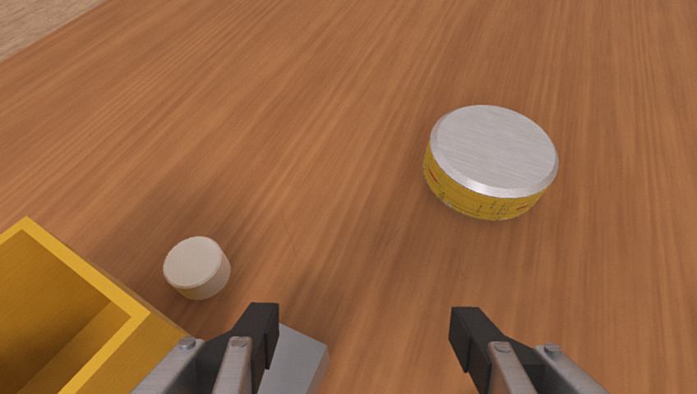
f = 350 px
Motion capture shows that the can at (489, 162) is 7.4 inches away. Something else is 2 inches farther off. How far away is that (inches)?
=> Going by the figure you gave, it's 9.4 inches.
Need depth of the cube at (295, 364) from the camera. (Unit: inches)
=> The depth is 5 inches.
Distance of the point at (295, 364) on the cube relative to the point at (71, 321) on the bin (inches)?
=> I get 4.3 inches.
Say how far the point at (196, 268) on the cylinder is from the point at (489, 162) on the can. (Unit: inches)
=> 6.3 inches
